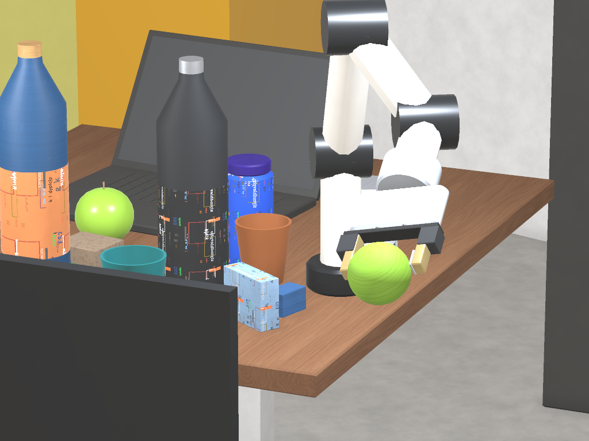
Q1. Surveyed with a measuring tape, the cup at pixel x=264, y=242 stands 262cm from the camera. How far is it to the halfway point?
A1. 131cm

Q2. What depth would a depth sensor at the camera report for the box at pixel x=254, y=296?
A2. Approximately 251cm

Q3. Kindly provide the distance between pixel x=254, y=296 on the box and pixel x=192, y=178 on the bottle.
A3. Approximately 12cm

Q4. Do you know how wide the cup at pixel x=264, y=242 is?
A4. Approximately 5cm

